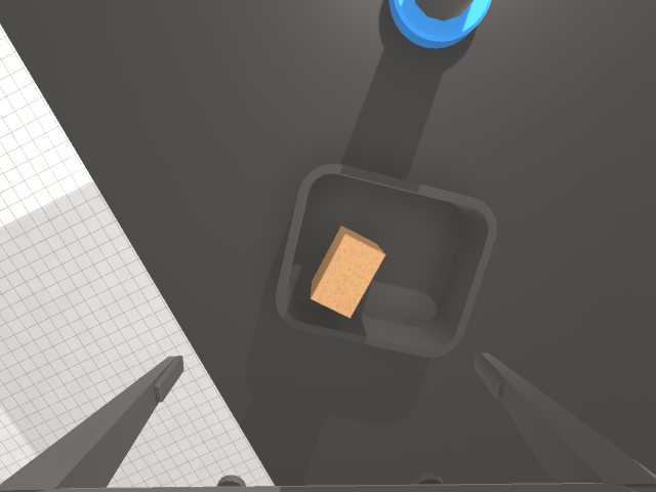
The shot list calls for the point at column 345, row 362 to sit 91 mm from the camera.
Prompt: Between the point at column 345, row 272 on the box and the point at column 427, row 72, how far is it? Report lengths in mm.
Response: 207 millimeters

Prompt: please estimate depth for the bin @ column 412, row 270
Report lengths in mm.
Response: 376 millimeters

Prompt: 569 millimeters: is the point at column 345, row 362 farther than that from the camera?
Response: no

